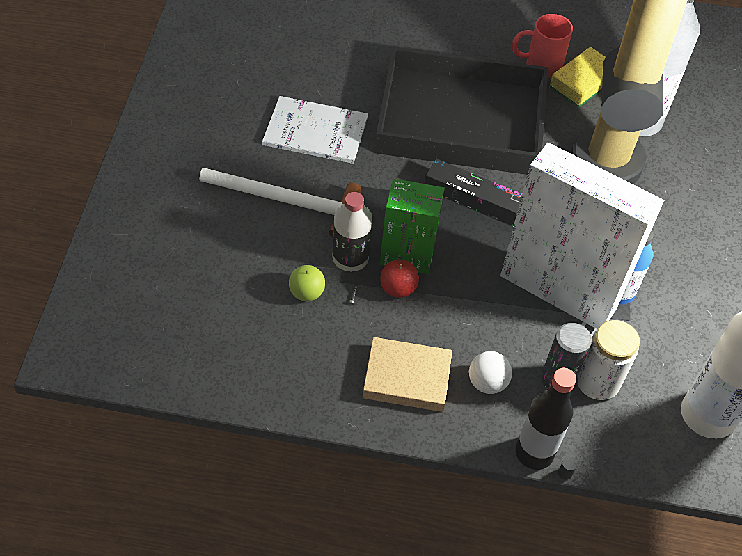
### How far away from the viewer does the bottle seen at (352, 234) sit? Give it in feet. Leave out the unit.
5.9

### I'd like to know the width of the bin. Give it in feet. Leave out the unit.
1

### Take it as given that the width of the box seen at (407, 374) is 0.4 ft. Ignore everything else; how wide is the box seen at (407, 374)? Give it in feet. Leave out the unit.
0.4

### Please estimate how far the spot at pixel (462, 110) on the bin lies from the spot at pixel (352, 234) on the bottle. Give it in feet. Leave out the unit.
1.4

